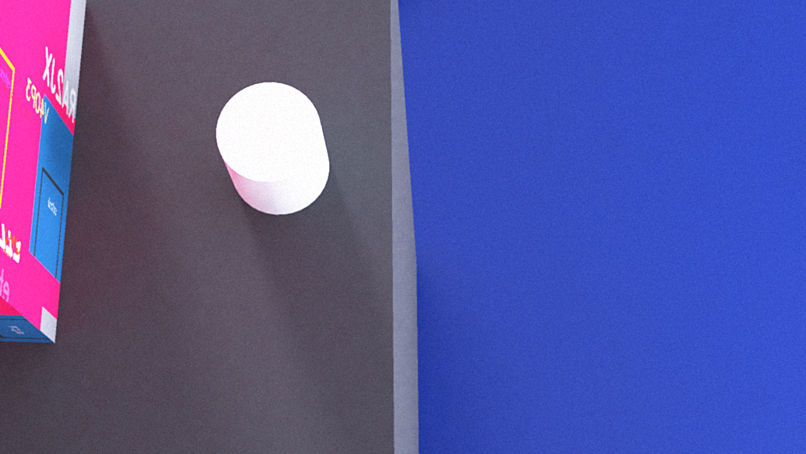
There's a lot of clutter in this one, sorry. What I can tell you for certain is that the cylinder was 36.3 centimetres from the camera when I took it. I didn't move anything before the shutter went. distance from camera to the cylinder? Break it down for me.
Distance ≈ 36.3 cm (given)
There's nothing to calculate: the depth is 36.3 cm.
